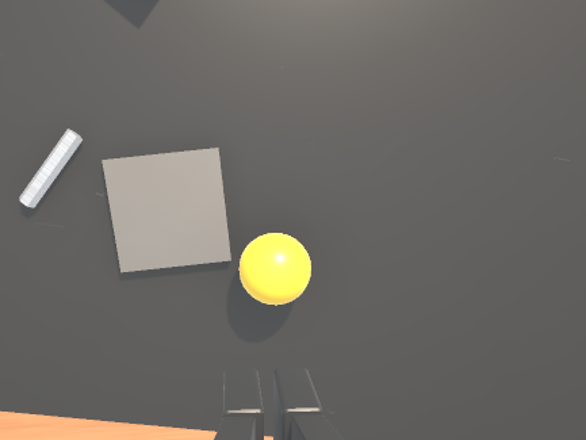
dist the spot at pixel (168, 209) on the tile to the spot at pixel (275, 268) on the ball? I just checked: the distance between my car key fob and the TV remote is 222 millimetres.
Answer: The straight-line distance between the spot at pixel (168, 209) on the tile and the spot at pixel (275, 268) on the ball is 72 millimetres.
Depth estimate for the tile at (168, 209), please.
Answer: The tile at (168, 209) has a depth from the camera of 261 millimetres.
